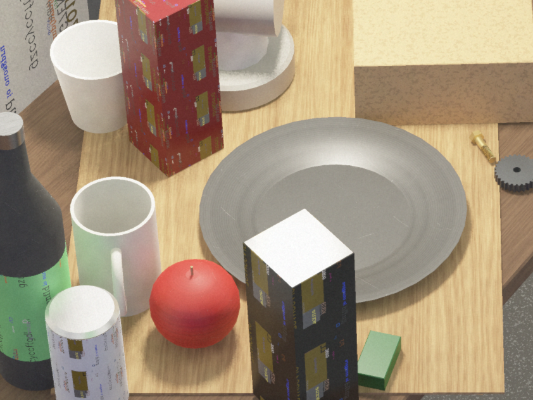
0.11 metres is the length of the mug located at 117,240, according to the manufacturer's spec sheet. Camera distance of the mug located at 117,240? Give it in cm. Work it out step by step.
Actual size ≈ 11.0 cm (given)
Edge pixels: (109, 177), (123, 316)
Size in pixels = √((123 − 109)² + (316 − 177)²) = 140 px
Focal length ≈ 2880 px
Depth = focal length × actual size ÷ size in pixels = 2880 × 11.0 ÷ 140 = 226.3 cm
